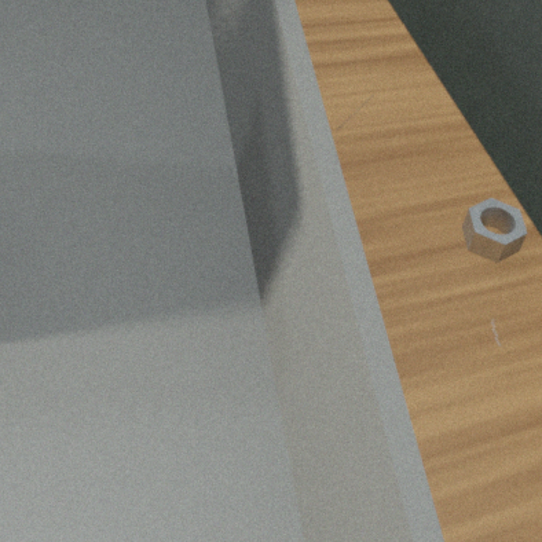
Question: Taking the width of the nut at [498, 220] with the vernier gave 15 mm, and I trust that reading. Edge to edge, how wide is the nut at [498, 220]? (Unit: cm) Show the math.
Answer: Physical span ≈ 1.5 cm (given)
There's nothing to calculate: the width is 1.5 cm.
